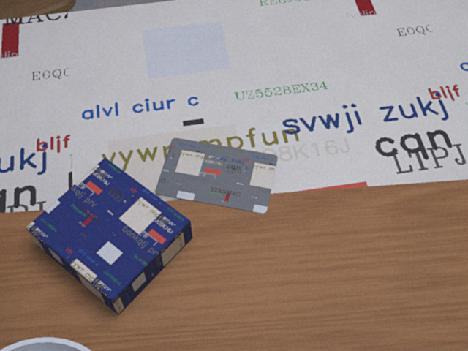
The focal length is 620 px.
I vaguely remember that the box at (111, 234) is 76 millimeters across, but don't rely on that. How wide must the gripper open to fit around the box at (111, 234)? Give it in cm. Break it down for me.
Depth: about 43.2 cm
Opposite edges: (66, 192), (159, 272)
Apparent span = sqrt((159 - 66)^2 + (272 - 192)^2) = 123 px
Actual span = depth * apparent span / focal length = 43.2 * 123 / 620 = 8.6 cm
